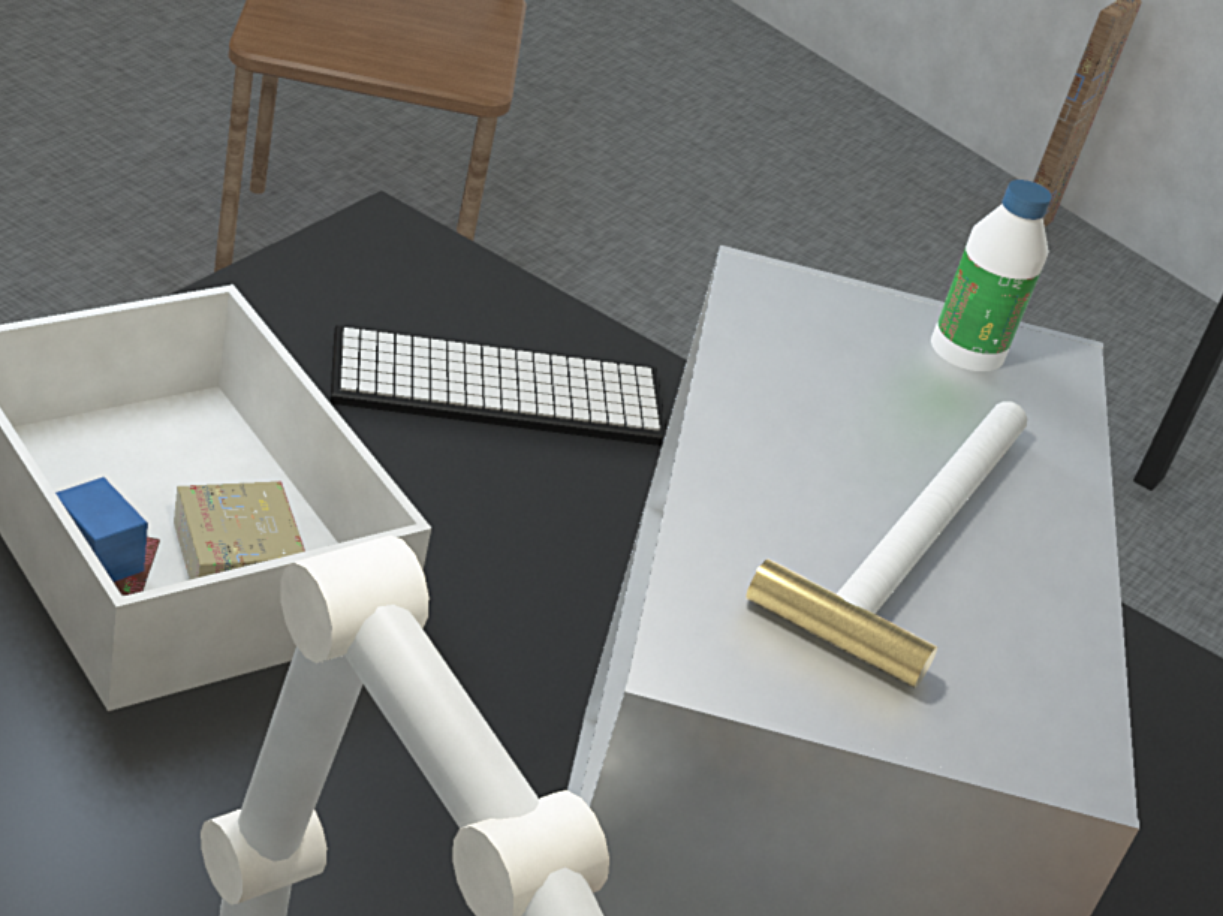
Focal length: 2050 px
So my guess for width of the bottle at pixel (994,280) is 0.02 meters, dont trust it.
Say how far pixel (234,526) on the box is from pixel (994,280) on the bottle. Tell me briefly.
Around 0.76 meters.

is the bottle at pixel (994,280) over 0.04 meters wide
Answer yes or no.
yes

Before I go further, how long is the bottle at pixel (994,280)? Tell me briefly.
It measures roughly 0.14 meters.

